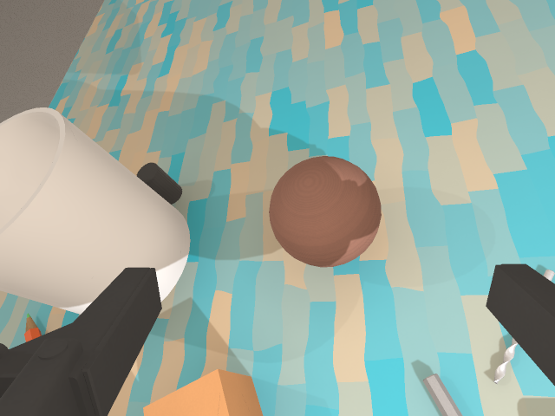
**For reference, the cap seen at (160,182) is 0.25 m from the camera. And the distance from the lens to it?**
0.25 m

